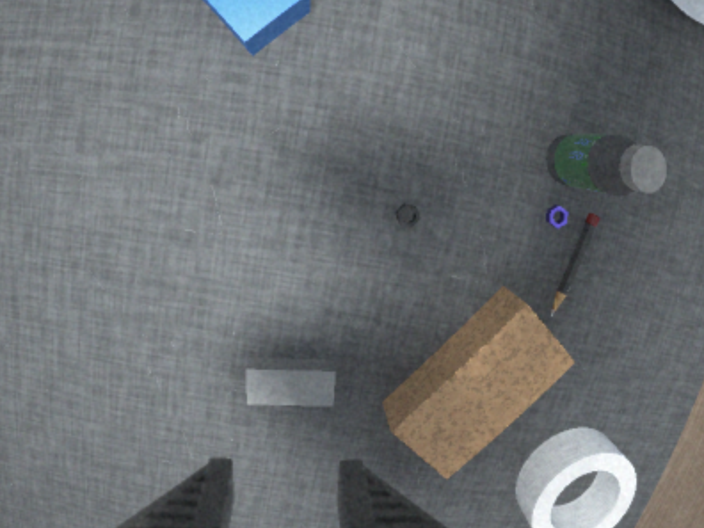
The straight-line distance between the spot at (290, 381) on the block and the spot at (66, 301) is 20 centimeters.
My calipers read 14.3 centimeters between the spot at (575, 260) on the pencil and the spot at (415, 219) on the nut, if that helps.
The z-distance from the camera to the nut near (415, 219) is 40.4 centimeters.
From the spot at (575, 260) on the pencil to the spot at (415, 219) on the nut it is 14.3 centimeters.
